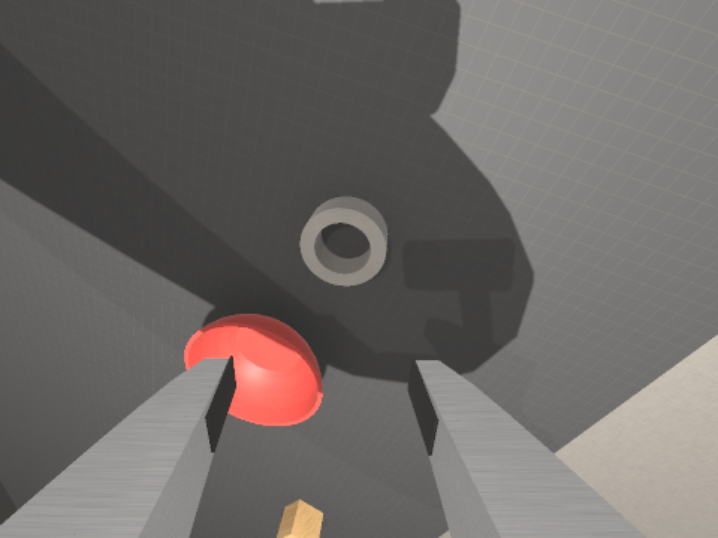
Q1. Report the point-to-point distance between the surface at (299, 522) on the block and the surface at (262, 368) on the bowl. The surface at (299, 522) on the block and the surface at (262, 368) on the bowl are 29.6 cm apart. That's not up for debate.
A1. 29.6 cm.

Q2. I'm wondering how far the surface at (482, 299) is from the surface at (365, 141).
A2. 15.6 cm.

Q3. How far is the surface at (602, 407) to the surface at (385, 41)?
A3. 35.2 cm.

